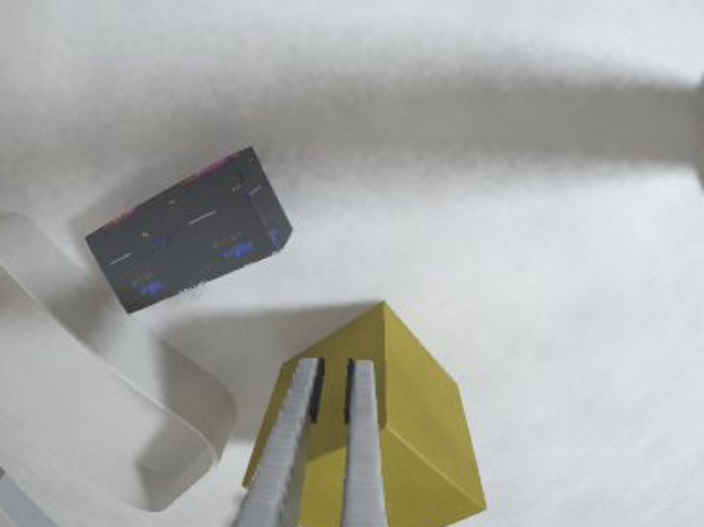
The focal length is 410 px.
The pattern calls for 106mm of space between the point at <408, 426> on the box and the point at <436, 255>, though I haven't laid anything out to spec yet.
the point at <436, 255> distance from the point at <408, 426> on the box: 87mm.
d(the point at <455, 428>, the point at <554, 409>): 101mm.
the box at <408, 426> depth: 137mm.
